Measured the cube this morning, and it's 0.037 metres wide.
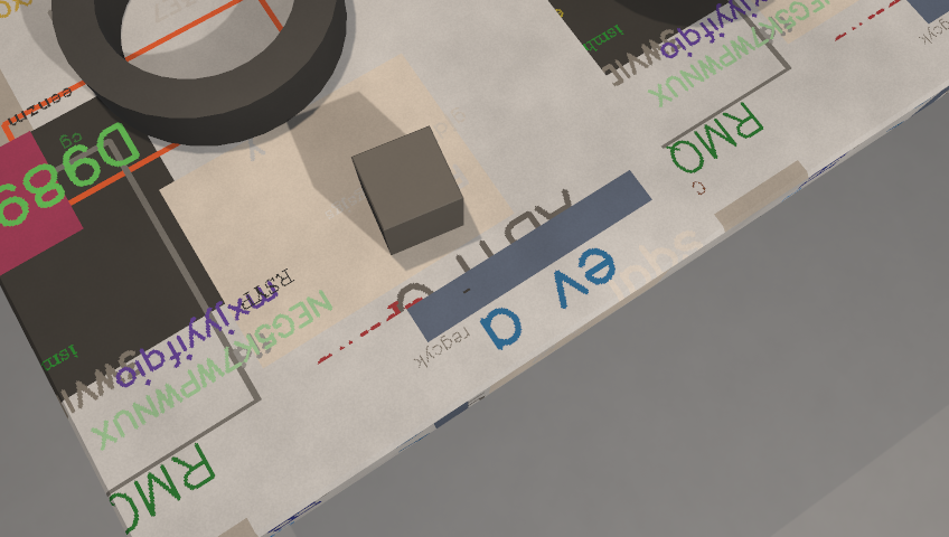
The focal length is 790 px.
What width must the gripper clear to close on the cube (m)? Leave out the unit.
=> 0.037
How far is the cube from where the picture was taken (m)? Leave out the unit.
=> 0.33
